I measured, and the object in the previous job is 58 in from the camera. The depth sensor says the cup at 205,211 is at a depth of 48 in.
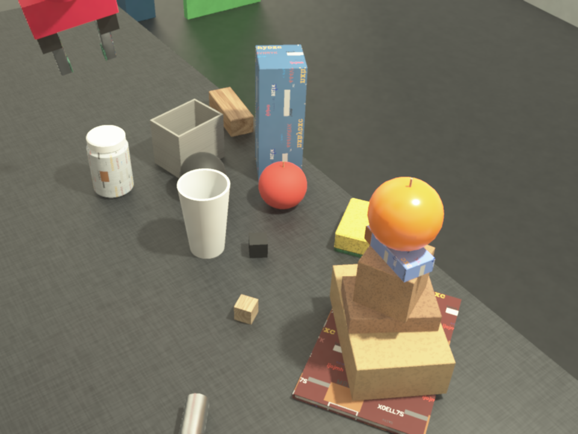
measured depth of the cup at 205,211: 48 in
